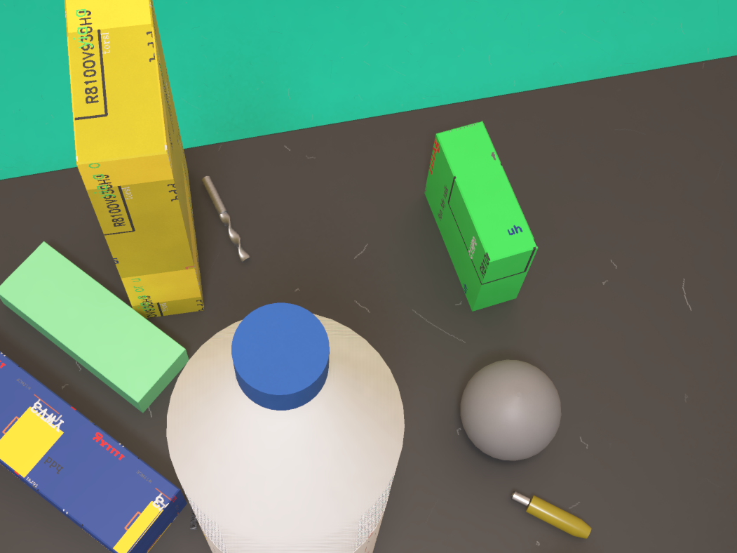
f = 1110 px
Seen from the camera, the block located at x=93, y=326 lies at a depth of 64.7 cm.
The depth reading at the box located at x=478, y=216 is 62.7 cm.
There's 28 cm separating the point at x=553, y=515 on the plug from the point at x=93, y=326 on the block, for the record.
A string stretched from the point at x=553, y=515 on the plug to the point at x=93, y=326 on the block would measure 28 cm.
